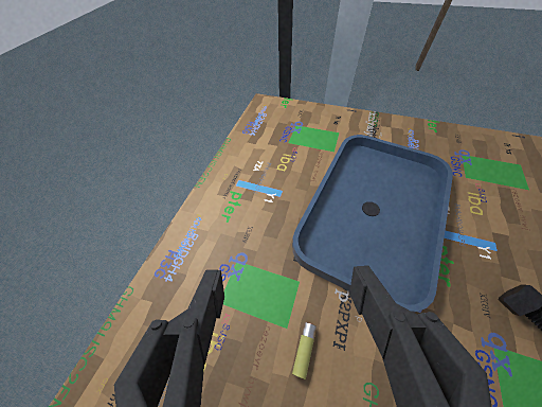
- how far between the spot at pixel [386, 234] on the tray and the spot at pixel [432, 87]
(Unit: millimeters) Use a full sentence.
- In the real scene, the spot at pixel [386, 234] on the tray and the spot at pixel [432, 87] are separated by 2495 mm, point to point.
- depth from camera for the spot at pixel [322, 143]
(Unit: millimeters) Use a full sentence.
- The range from the camera to the spot at pixel [322, 143] is 434 mm.
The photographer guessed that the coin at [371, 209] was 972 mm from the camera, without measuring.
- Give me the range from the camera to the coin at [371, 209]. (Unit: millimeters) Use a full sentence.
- The distance from the camera to the coin at [371, 209] is 342 mm.
